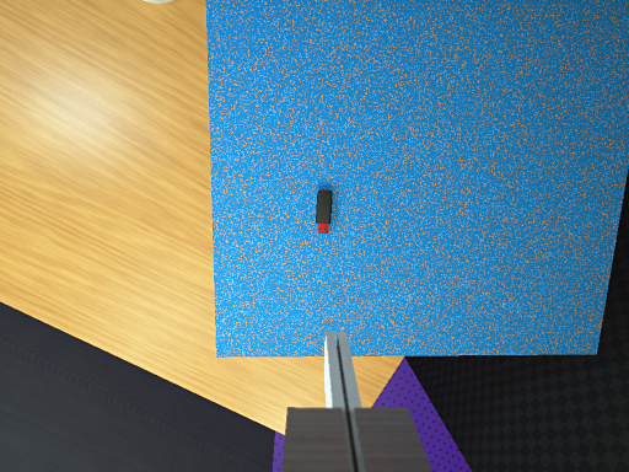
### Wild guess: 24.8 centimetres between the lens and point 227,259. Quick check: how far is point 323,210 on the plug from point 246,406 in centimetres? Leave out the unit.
27.4

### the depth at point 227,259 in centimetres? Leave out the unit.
43.6

